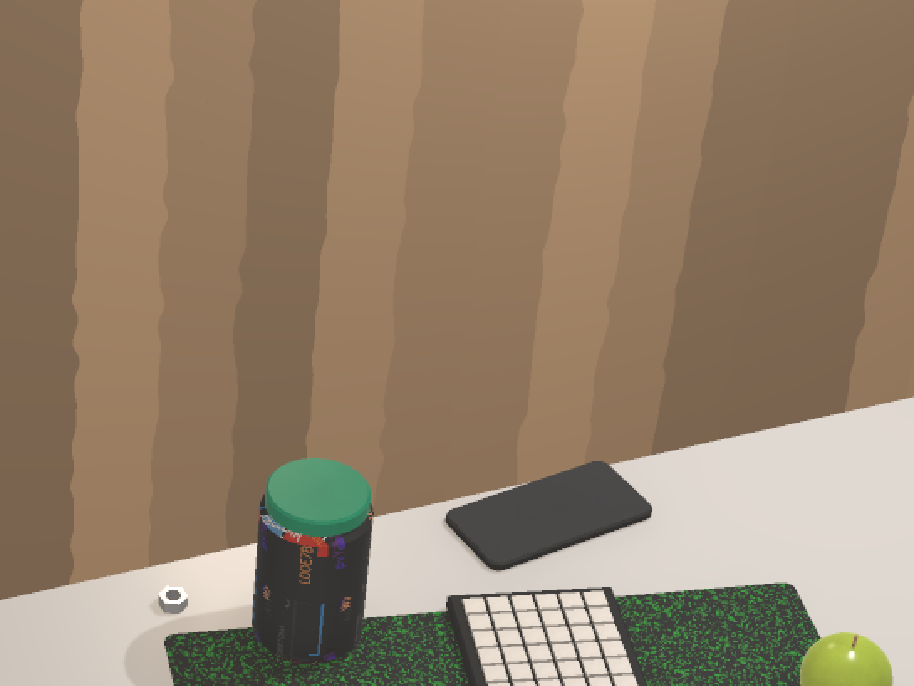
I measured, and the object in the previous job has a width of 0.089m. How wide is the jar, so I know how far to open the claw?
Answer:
0.08m
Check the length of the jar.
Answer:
0.15m
